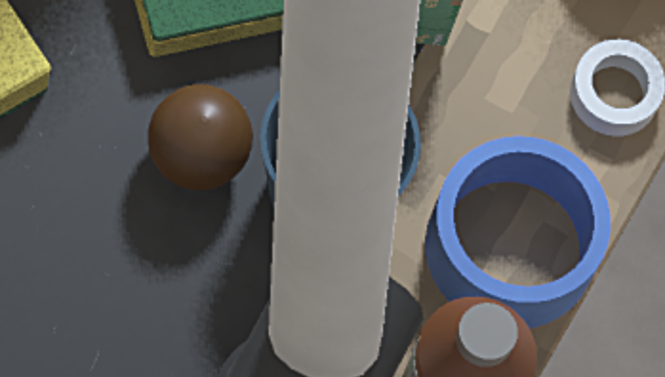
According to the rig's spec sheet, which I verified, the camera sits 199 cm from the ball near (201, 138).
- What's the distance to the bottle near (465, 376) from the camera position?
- 193 cm.
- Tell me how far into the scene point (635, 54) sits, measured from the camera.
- It's 206 cm away.
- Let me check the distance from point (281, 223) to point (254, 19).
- It comes to 32 cm.
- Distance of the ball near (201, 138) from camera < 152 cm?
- no
